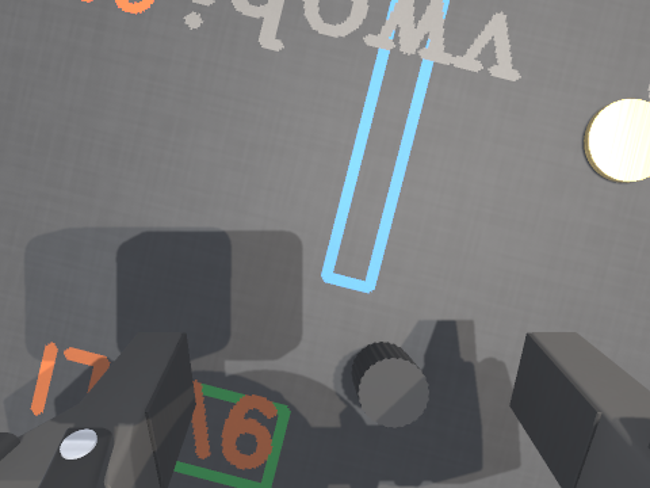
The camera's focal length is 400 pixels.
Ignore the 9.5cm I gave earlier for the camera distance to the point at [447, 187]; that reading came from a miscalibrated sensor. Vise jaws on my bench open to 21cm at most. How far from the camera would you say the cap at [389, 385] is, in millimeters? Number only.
106
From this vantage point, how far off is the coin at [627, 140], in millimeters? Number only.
121
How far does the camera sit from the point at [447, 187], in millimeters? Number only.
121
